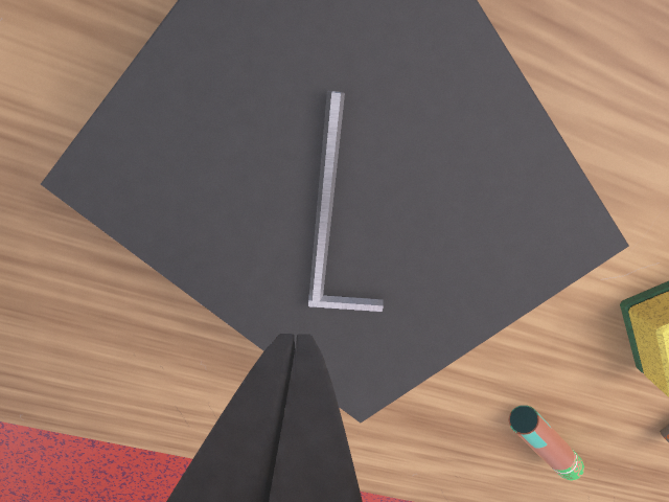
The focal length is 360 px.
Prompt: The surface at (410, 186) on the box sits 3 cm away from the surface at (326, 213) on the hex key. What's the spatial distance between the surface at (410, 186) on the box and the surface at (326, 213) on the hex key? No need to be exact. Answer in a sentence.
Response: The straight-line distance between the surface at (410, 186) on the box and the surface at (326, 213) on the hex key is 3 cm.

